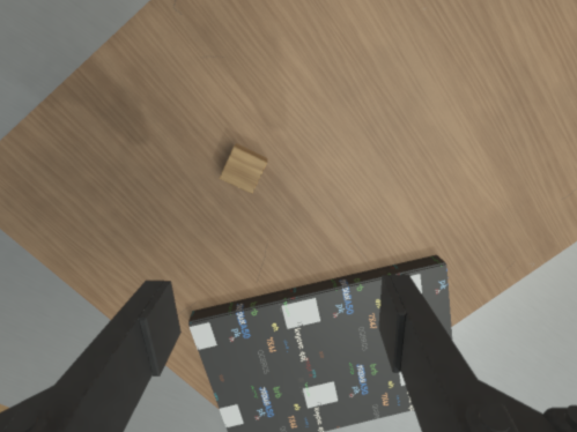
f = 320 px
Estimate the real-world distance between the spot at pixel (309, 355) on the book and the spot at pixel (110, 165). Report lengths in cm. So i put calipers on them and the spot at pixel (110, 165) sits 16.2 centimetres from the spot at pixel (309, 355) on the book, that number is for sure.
16.2 centimetres
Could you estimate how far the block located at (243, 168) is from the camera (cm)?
16.5 centimetres
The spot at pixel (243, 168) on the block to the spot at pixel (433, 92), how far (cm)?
11.1 centimetres
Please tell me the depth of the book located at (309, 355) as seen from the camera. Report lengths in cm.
20.9 centimetres
